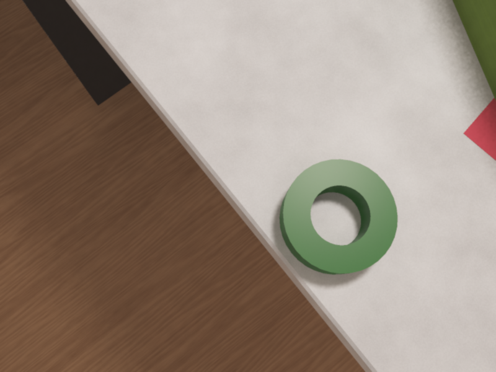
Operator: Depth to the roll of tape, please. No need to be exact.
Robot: about 0.26 m
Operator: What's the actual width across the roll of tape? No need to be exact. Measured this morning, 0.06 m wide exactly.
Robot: 0.06 m
